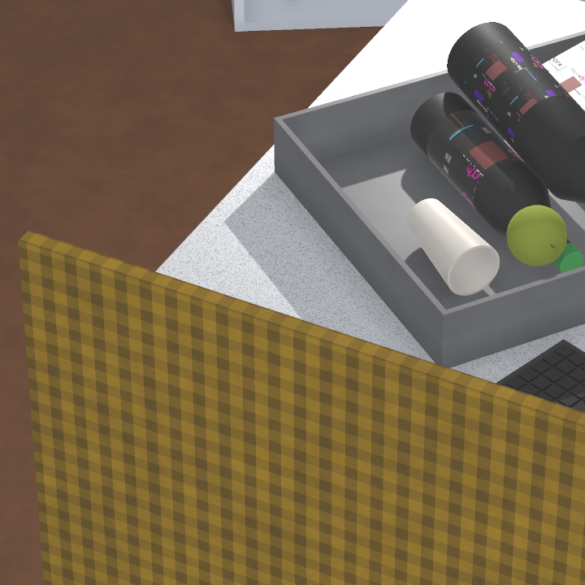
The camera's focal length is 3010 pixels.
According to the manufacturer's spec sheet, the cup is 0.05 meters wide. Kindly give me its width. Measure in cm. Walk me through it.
True size ≈ 5.0 cm (your figure)
No estimate is needed, so the answer is 5.0 cm.
